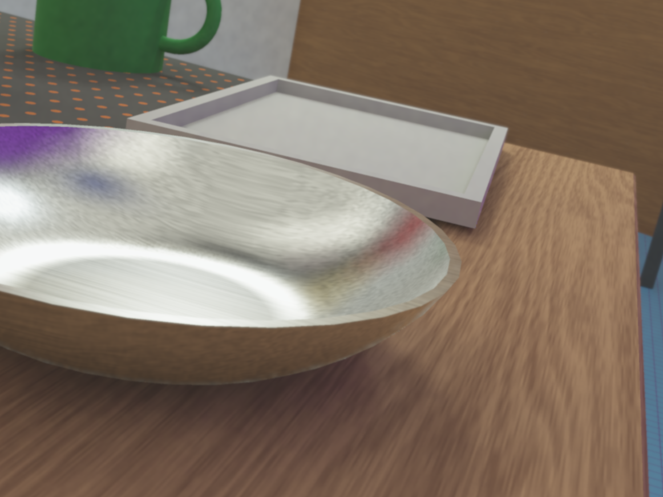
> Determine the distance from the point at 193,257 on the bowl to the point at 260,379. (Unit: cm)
9.2 cm.
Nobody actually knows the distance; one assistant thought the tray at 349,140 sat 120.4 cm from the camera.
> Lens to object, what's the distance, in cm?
50.2 cm.
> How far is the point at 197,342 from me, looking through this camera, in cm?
17.4 cm.
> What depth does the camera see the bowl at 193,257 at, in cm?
28.8 cm.
